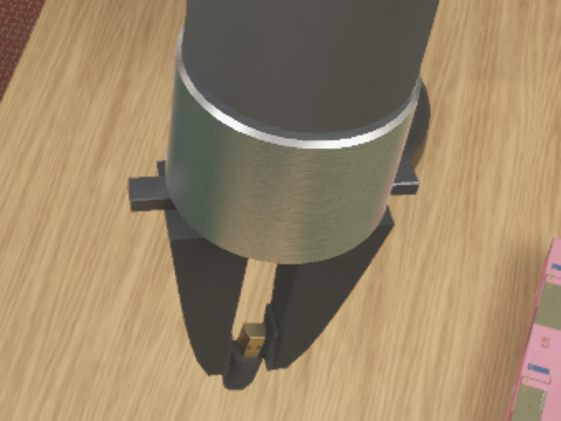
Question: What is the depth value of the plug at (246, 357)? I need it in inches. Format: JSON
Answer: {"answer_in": 17.2}

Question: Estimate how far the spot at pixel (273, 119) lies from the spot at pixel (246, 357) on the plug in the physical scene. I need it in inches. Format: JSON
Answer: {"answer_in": 6}

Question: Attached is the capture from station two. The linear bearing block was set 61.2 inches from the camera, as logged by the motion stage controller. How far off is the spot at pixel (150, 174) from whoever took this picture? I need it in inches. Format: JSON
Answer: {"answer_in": 35.1}

